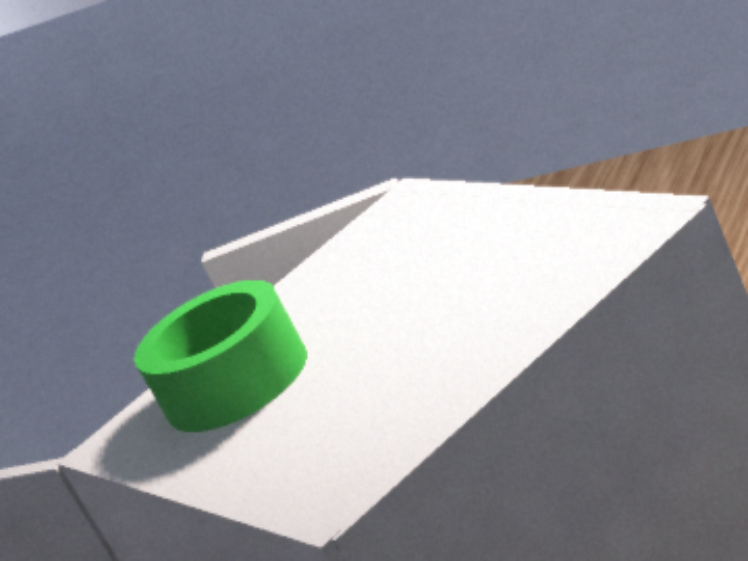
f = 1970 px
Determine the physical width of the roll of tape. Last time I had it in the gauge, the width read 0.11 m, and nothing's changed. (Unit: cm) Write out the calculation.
Physical size: about 11.0 cm (given)
So the width is 11.0 cm.
